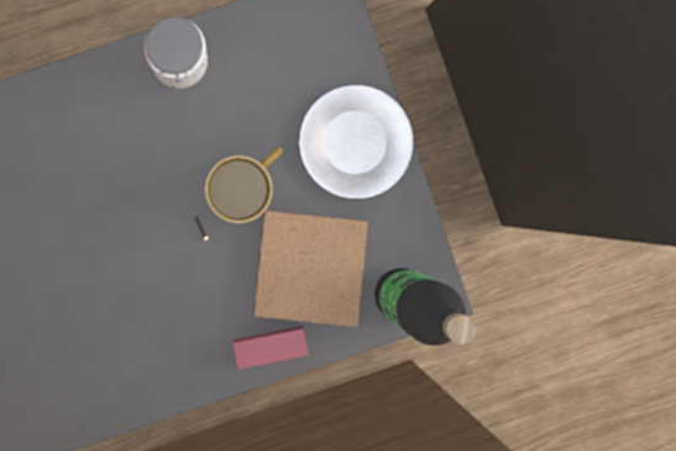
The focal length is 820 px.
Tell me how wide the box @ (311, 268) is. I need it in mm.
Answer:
Approx. 143 mm
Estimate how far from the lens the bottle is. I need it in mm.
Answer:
Approx. 949 mm
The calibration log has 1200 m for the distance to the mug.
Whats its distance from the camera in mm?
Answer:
That 1200 m doesn't fit this picture. I'd estimate 1170 mm.
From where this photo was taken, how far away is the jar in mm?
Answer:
Approx. 1050 mm
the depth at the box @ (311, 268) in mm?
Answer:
Approx. 1145 mm
